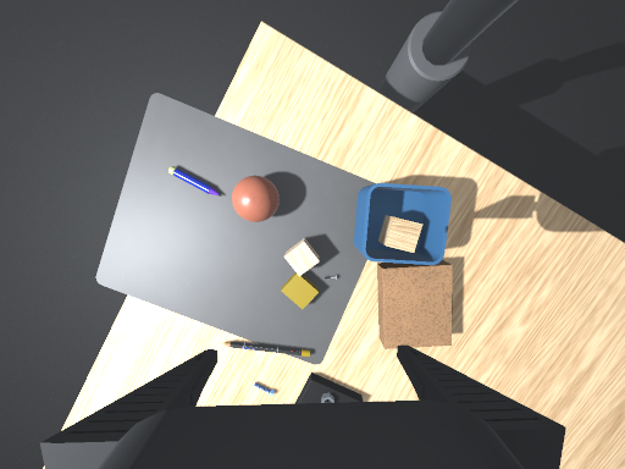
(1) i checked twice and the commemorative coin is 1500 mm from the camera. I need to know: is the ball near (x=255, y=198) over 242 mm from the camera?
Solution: Yes.
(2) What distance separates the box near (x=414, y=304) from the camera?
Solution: 395 mm.
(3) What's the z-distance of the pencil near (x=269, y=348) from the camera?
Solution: 432 mm.
